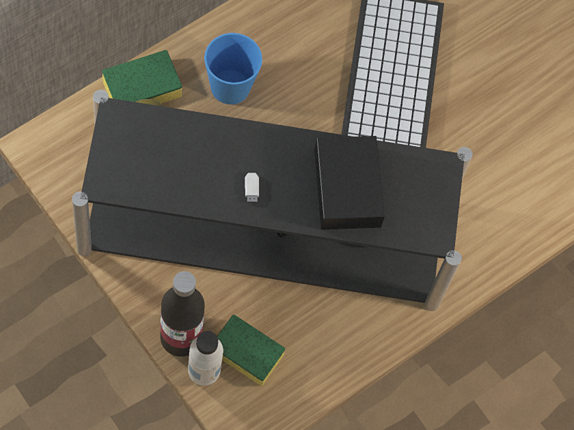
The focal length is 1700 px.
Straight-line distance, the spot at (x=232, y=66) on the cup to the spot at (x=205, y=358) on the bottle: 51 cm.
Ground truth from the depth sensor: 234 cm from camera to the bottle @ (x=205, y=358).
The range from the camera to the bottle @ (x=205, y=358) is 234 cm.
